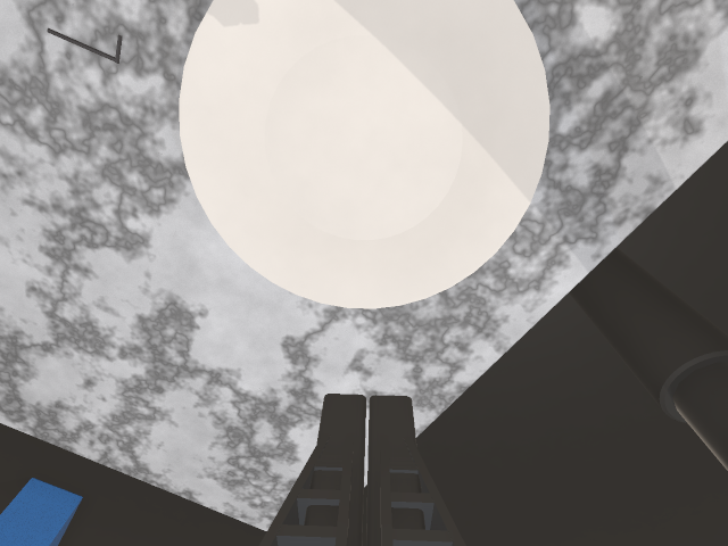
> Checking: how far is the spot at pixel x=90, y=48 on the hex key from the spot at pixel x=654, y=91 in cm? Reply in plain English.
Going straight from the spot at pixel x=90, y=48 on the hex key to the spot at pixel x=654, y=91 covers 39 cm.
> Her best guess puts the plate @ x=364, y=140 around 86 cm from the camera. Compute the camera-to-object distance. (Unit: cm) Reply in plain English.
The z-distance from the camera to the plate @ x=364, y=140 is 30 cm.
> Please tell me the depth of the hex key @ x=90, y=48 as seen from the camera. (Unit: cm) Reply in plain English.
Seen from the camera, the hex key @ x=90, y=48 lies at a depth of 28 cm.
